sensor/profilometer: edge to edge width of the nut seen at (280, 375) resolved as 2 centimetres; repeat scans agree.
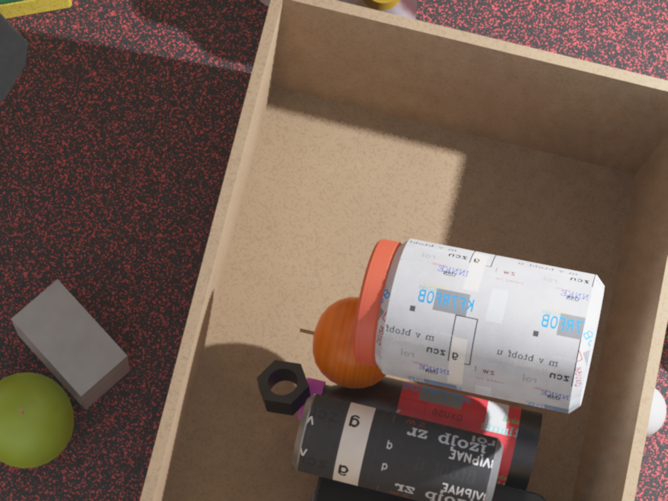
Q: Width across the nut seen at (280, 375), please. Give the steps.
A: Real size = 2.0 cm (your figure)
Answer: 2.0 cm
